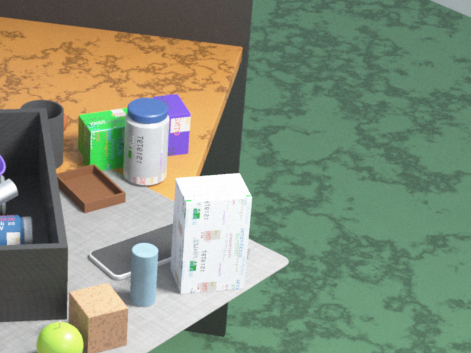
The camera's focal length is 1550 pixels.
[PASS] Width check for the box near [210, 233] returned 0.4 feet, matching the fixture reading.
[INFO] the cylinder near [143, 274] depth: 8 feet.
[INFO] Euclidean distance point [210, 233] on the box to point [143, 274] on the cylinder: 0.4 feet.
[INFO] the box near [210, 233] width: 0.4 feet.
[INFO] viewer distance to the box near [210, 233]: 8 feet.
